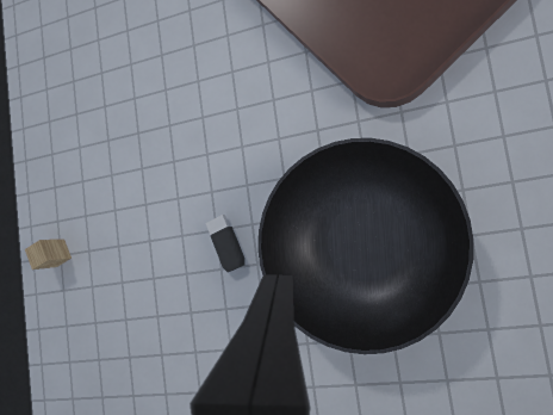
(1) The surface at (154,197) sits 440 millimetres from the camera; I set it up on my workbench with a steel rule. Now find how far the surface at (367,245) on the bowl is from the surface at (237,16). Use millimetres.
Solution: ~271 millimetres.
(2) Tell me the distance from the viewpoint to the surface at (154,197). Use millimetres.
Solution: 440 millimetres.
